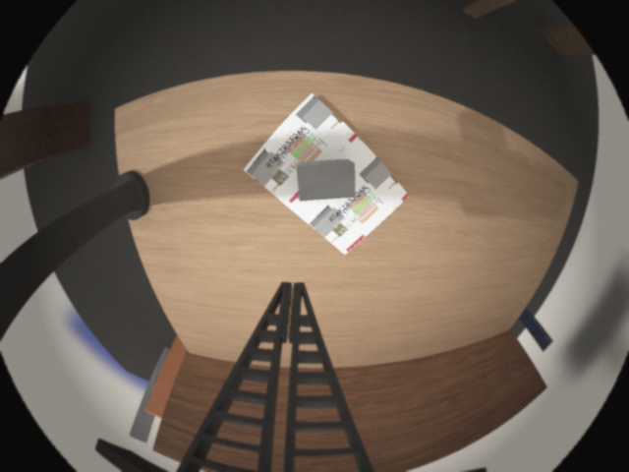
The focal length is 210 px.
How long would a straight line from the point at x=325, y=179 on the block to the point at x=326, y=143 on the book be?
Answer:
Approx. 58 mm.
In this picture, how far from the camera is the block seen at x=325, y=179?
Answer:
Approx. 224 mm.
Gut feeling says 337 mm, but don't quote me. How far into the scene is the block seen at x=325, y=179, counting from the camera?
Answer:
Approx. 224 mm.
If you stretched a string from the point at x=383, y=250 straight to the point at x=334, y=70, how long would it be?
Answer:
Approx. 1017 mm.
